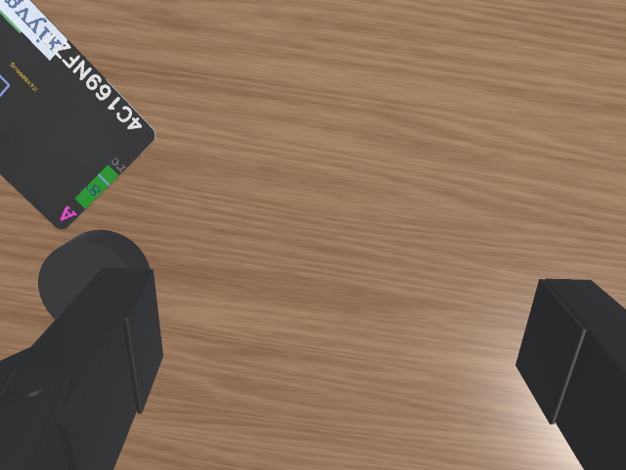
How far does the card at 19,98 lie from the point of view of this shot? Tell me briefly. Somewhere near 170 mm.
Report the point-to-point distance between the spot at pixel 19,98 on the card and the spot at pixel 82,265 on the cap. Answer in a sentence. It comes to 63 mm.
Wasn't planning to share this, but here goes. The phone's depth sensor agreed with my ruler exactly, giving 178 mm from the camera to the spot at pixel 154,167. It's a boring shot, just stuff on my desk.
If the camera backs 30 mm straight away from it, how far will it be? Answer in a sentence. It works out to 208 mm.
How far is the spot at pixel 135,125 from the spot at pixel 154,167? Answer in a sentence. I get 16 mm.
